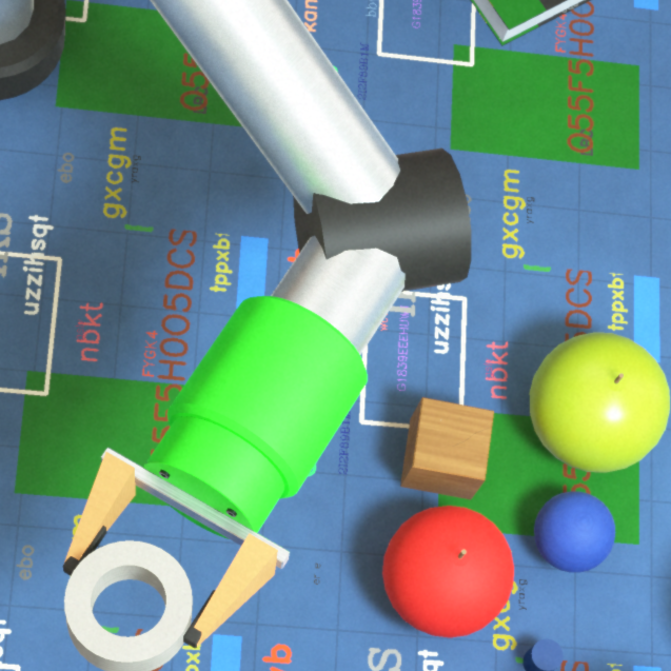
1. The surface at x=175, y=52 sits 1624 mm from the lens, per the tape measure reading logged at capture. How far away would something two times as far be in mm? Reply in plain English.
That comes to 3248 mm.
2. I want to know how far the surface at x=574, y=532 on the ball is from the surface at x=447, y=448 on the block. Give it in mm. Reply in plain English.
It comes to 108 mm.
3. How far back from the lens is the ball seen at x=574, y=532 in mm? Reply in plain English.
It's 1474 mm away.
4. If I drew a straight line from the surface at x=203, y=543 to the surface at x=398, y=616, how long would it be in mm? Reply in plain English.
149 mm
